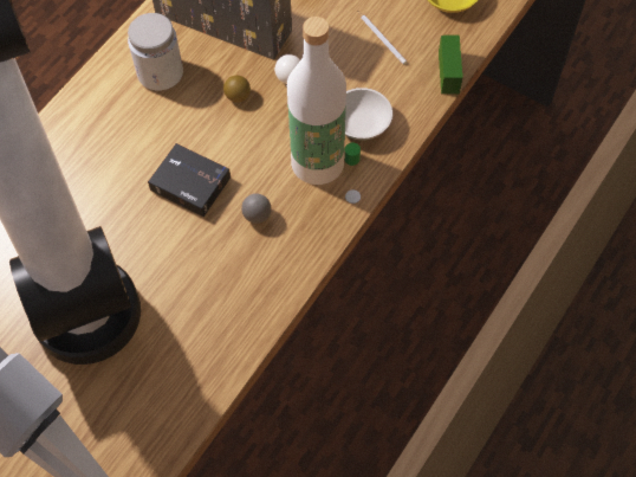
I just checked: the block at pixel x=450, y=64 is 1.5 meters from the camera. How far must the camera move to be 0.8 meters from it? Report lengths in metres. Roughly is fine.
0.7 meters.
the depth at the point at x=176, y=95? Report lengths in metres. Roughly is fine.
About 1.5 meters.
